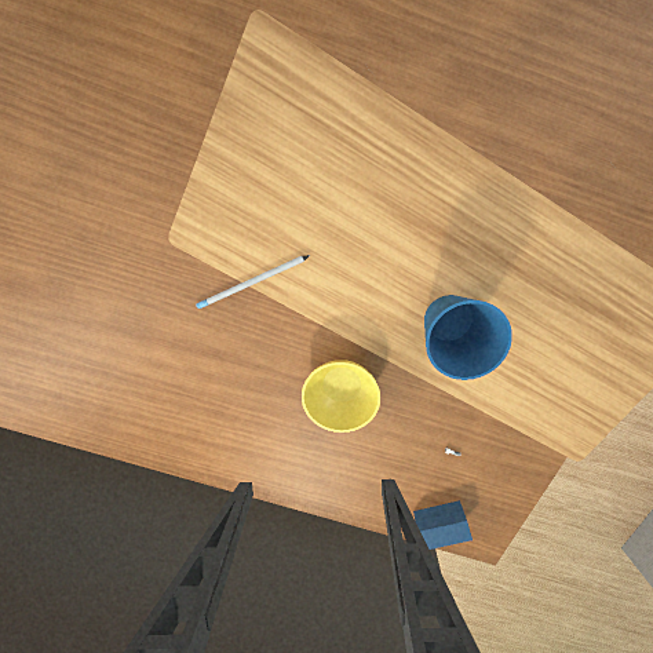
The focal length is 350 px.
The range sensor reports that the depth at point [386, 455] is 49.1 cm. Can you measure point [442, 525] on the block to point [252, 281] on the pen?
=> 42.1 cm
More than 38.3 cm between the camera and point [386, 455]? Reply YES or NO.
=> YES
